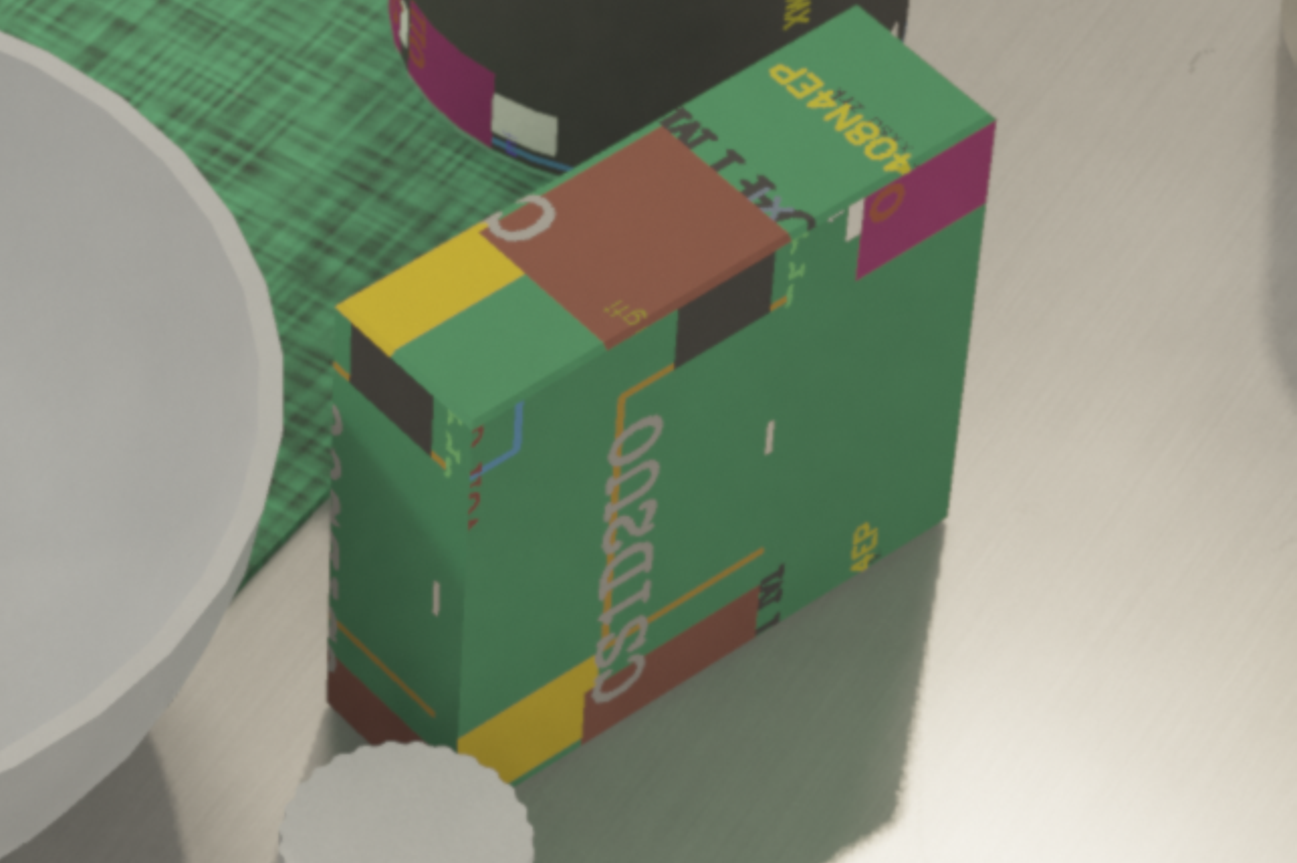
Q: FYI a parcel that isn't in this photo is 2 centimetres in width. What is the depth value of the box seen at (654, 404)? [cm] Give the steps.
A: Real size ≈ 9.9 cm
Edges: (329, 606), (987, 197)
Size in the image = √((987 − 329)² + (606 − 197)²) = 775 px
Focal length ≈ 6920 px
Depth = focal length × real size / size in the image = 6920 × 9.9 / 775 = 88.4 cm
